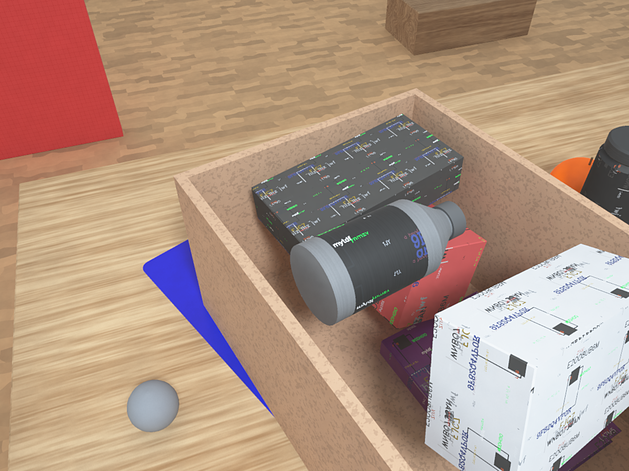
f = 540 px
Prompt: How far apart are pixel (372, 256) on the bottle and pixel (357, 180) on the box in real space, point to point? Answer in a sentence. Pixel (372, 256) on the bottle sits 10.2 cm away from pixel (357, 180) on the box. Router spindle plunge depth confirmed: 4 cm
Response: It comes to 10.2 cm.

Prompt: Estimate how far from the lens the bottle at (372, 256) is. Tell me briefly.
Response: 33.5 cm from the camera.

